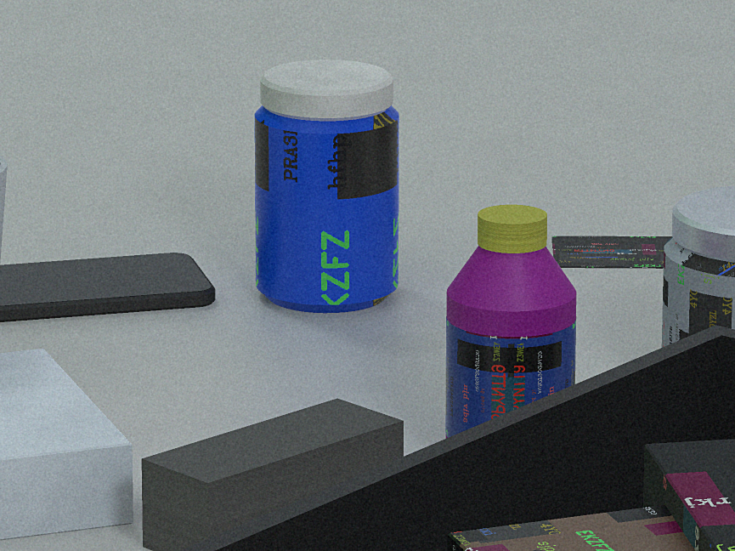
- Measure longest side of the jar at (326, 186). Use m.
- about 0.12 metres
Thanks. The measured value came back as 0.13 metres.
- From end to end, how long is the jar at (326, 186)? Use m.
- 0.13 metres
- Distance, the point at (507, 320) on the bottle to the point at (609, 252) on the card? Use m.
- about 0.38 metres
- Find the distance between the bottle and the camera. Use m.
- about 1.87 metres
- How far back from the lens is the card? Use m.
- about 2.24 metres
